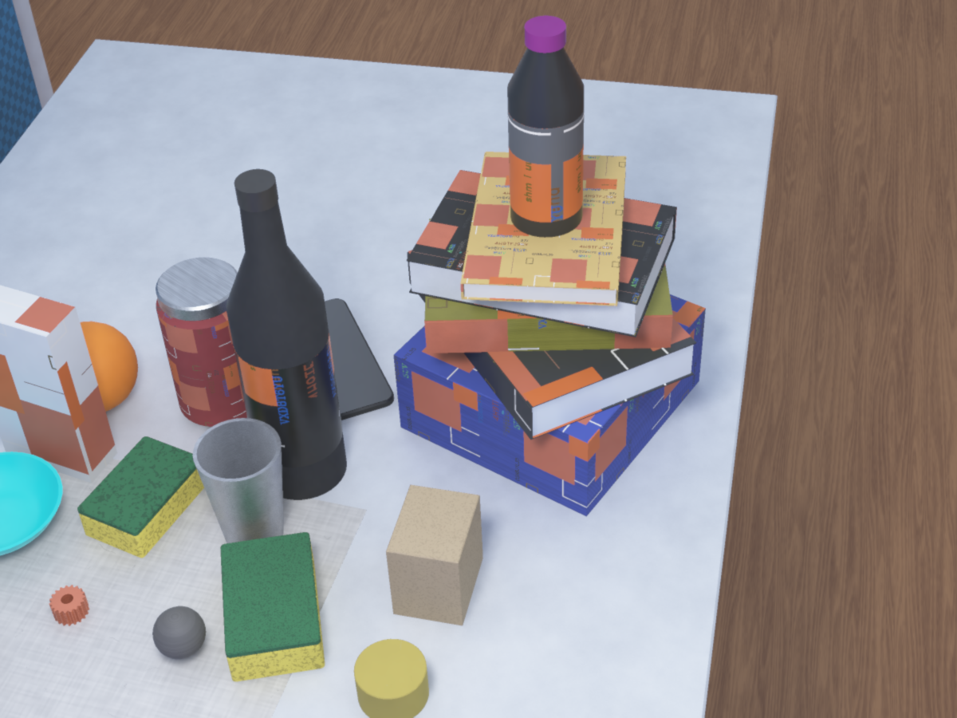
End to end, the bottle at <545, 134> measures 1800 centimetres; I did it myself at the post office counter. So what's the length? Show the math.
1800 centimetres can't be right, so I'll go by the picture.
Distance ≈ 111.9 cm
Opposite edges: (545, 16), (545, 237)
Size in pixels = 237 - 16 = 221 px
Focal length ≈ 1490 px
Real size = distance × size in pixels / focal length = 111.9 × 221 / 1490 = 16.6 cm
